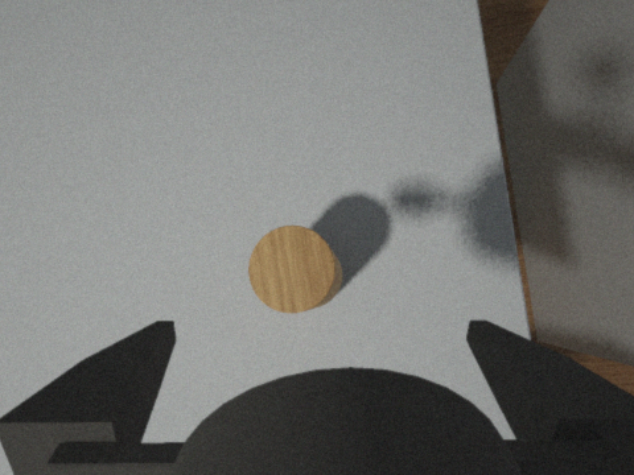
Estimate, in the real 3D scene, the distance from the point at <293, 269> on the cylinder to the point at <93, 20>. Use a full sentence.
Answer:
The 3D distance between the point at <293, 269> on the cylinder and the point at <93, 20> comes to 35 cm.
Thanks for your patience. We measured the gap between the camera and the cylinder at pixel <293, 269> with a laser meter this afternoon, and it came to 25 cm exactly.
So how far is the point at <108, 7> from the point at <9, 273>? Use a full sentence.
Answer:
In the real scene, the point at <108, 7> and the point at <9, 273> are separated by 28.7 cm, point to point.
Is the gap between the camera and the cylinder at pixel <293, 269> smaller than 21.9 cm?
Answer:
No.
